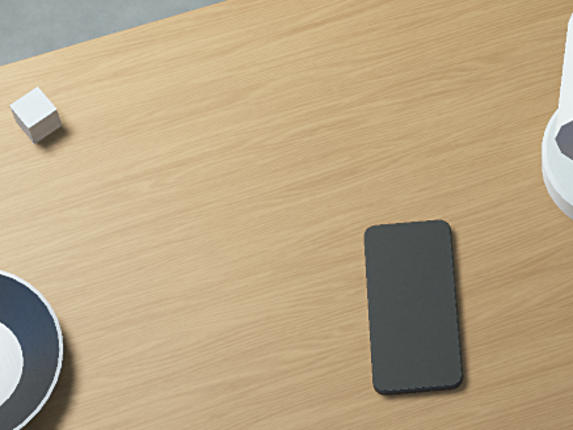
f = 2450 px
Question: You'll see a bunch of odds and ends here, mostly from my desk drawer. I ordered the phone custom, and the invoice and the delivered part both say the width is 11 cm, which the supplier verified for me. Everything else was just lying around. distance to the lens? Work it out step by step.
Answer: Physical size = 11.0 cm (your figure)
Endpoints: (369, 311), (457, 303)
Size in the image = √((457 − 369)² + (311 − 303)²) = 88 px
Distance from the camera = focal length × physical size ÷ size in the image = 2450 × 11.0 ÷ 88 = 306.2 cm
